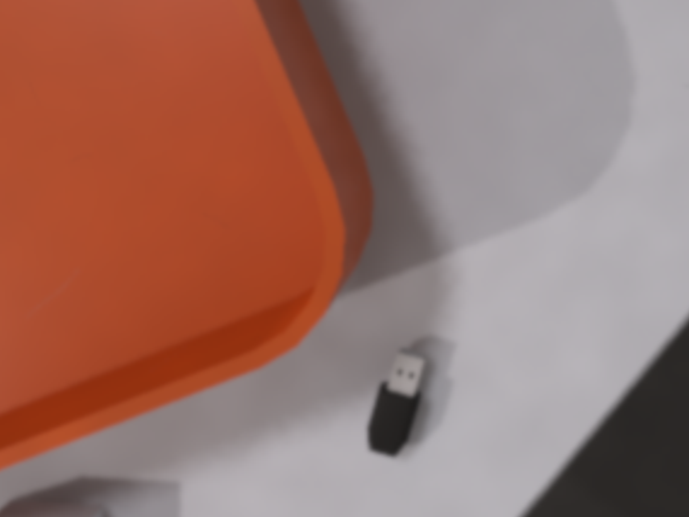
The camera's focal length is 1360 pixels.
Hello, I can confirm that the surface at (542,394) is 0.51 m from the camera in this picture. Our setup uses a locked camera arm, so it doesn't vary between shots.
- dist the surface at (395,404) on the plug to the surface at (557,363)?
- 0.063 m
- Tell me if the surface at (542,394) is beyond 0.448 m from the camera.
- yes
